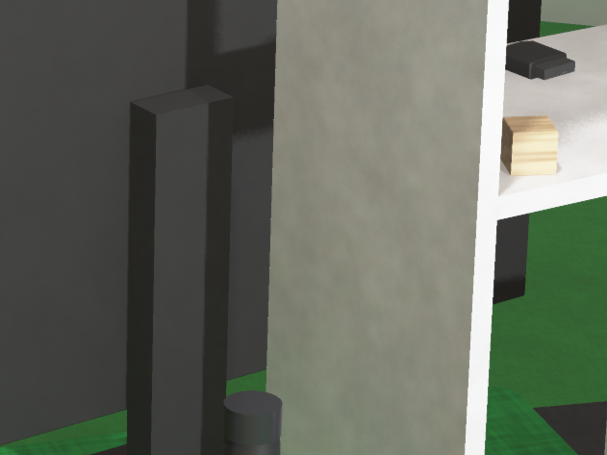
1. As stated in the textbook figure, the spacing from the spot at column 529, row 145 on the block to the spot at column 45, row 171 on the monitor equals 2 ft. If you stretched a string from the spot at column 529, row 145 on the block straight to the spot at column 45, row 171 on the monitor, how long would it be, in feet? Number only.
2
